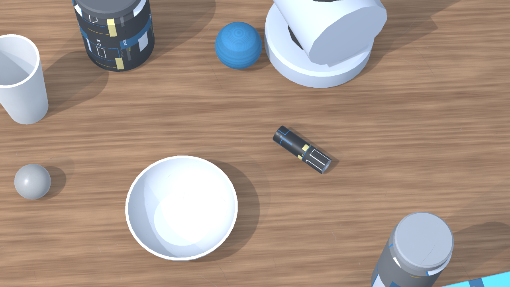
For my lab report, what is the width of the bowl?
122 mm
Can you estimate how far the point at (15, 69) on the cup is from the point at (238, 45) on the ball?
259 mm
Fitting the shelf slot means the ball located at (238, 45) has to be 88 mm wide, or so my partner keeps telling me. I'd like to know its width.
55 mm
